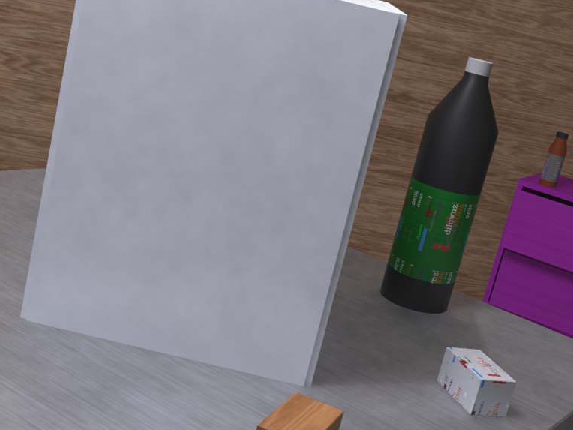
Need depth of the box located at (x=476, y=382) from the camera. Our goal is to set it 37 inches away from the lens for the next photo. It's 37.3 inches away.
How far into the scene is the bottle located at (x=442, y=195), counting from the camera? That's 46.5 inches.
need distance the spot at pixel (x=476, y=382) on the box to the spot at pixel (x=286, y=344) Just about 7.5 inches.
